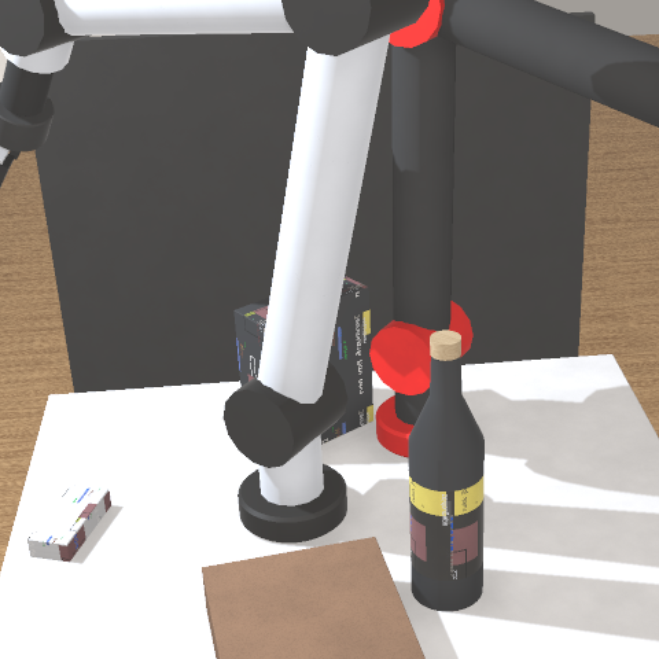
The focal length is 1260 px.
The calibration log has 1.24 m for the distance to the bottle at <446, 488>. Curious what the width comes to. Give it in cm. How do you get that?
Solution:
Distance = 124.0 cm (from the question)
Endpoints: (409, 471), (483, 471)
Size in the image = 483 − 409 = 74 px
True size = distance × size in the image ÷ focal length = 124.0 × 74 ÷ 1260 = 7.3 cm
